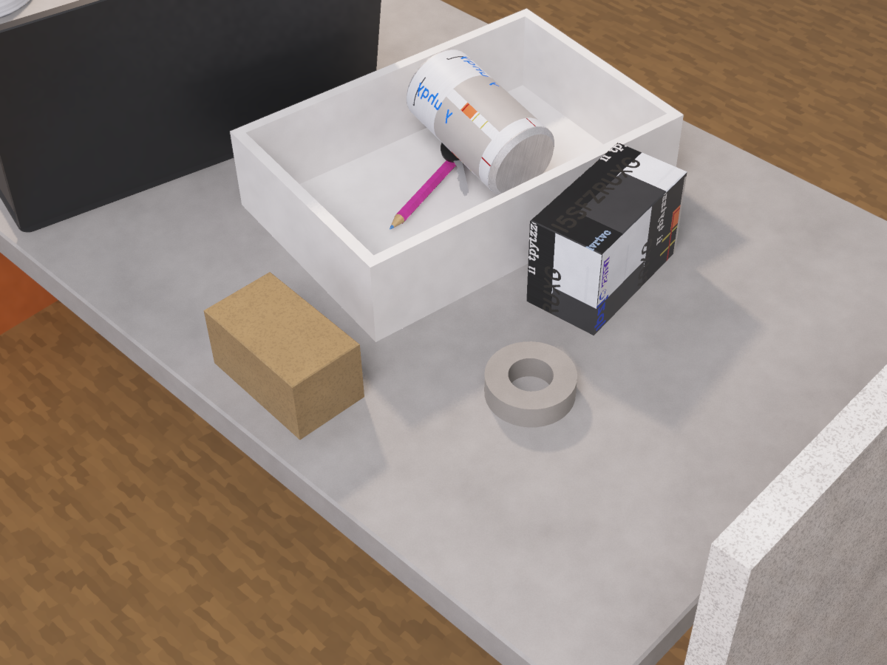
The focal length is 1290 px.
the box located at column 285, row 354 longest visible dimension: 11.6 cm.
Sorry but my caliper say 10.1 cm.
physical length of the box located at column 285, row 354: 10.1 cm.
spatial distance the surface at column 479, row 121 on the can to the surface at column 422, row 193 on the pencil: 7.3 cm.
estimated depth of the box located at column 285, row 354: 75.9 cm.
